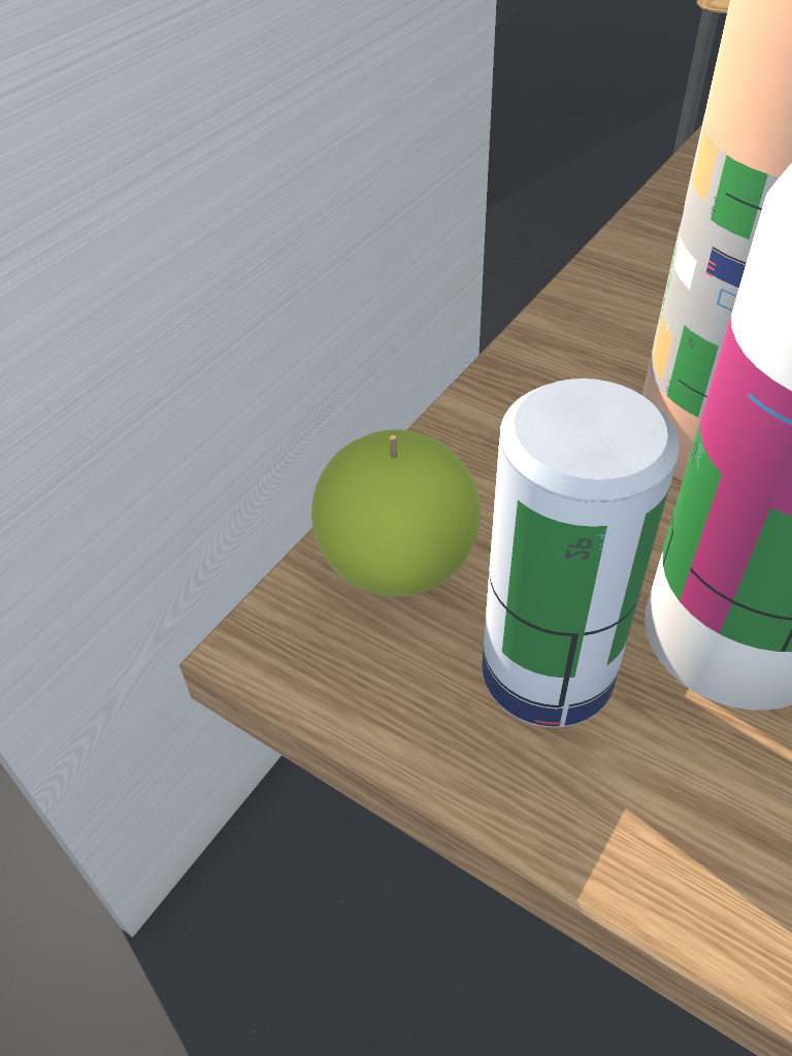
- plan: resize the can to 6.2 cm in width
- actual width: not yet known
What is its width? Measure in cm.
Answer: That'd be about 5.1 cm.
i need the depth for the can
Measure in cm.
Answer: Depth: 27.1 cm.
